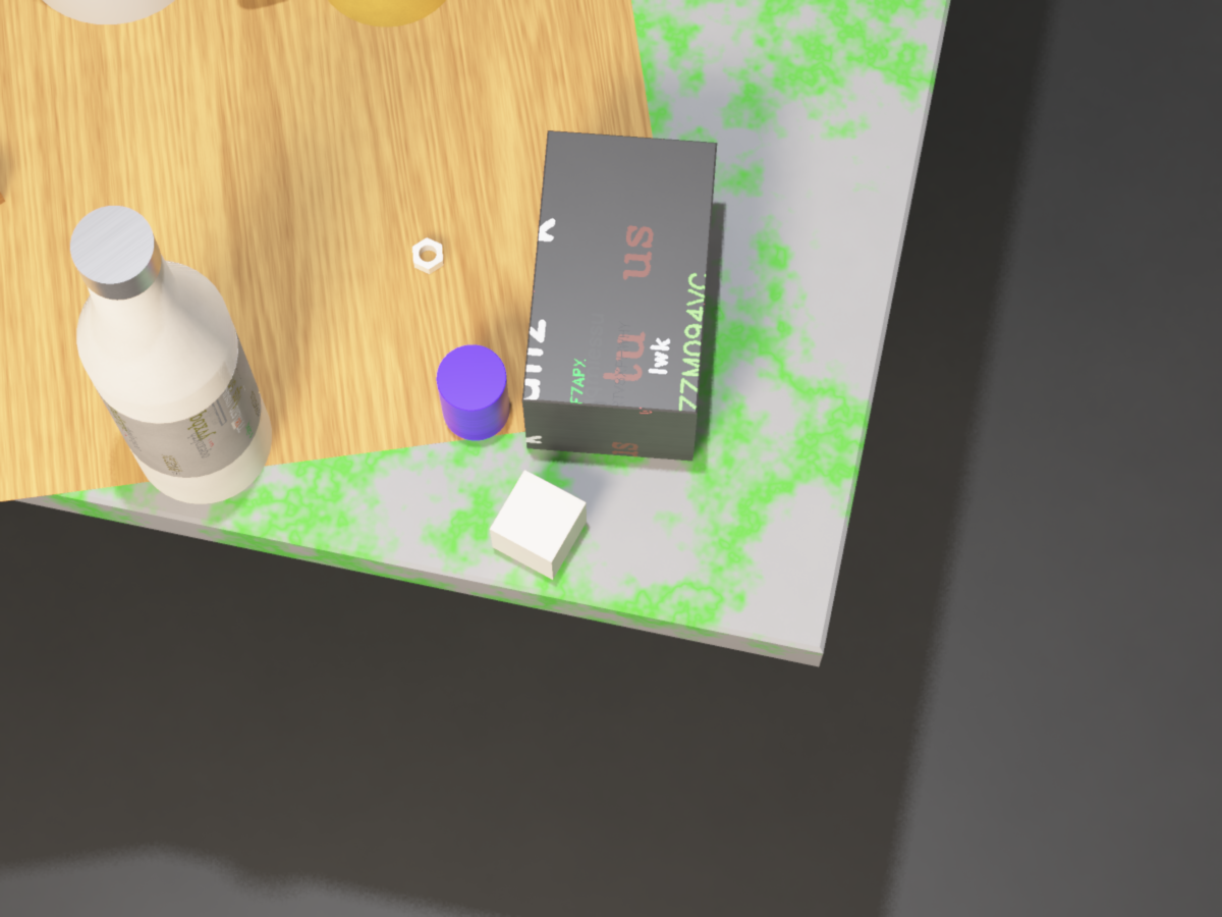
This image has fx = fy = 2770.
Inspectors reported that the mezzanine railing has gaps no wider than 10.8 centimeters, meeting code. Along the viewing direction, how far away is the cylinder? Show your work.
Physical size ~ 2.9 cm
Edges: (440, 398), (507, 387)
Size in pixels = sqrt((507 - 440)**2 + (398 - 387)**2) = 68 px
Depth = focal length * physical size / size in pixels = 2770 * 2.9 / 68 = 118.1 cm
